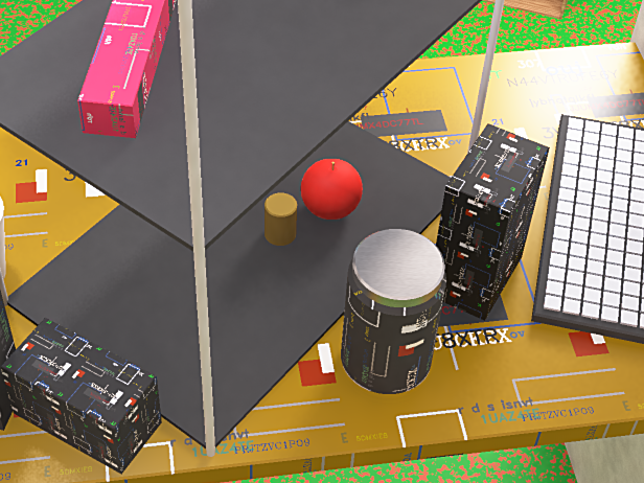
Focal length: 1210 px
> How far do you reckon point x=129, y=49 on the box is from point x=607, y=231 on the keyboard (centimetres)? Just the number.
57.4
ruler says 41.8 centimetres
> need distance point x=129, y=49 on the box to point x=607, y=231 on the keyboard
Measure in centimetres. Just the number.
41.8
